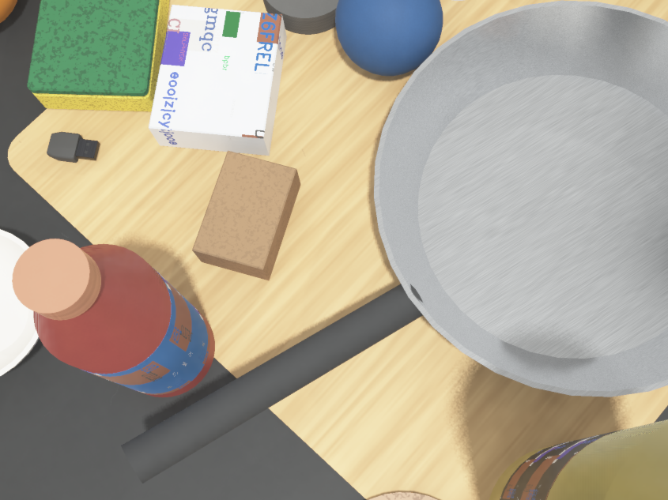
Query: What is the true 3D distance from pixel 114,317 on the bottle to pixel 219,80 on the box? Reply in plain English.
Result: Roughly 207 mm in a straight line.
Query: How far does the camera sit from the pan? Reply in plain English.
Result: Roughly 484 mm from the viewpoint.
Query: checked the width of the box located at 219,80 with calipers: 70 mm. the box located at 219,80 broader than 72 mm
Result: no
